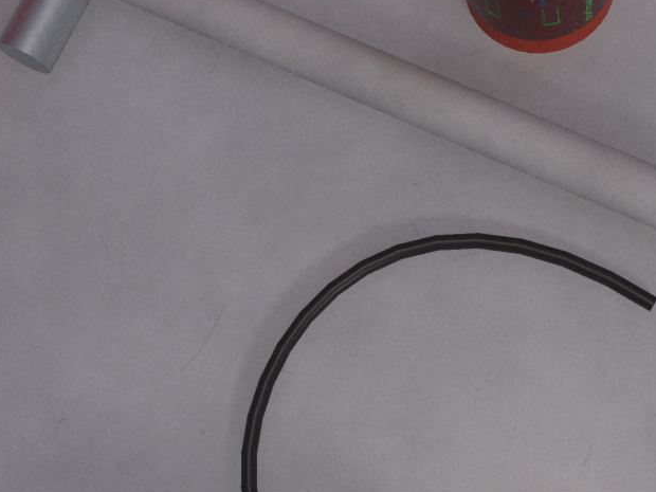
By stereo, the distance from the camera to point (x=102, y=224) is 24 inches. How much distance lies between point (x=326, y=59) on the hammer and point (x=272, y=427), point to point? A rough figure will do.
It comes to 5 inches.
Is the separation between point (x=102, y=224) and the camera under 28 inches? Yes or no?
yes
